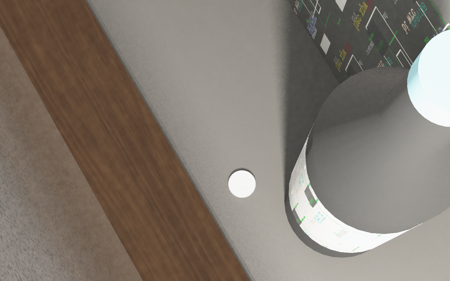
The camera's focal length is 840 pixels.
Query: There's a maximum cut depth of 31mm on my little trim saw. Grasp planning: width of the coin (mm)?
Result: 19mm.
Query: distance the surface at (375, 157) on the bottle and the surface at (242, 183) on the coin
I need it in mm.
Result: 230mm.
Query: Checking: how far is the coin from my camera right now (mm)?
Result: 573mm.
